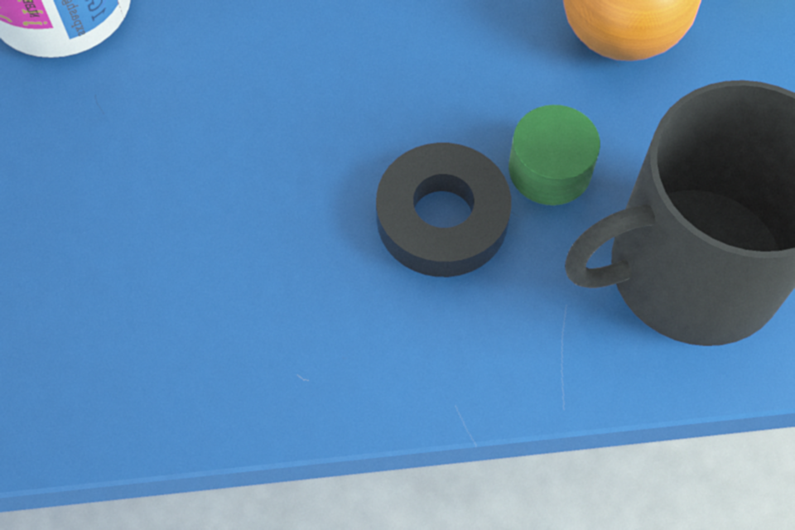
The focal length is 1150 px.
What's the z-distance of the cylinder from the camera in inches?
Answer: 23.5 inches
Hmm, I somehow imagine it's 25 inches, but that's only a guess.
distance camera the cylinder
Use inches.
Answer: 23.5 inches
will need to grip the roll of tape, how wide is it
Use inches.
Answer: 2.7 inches
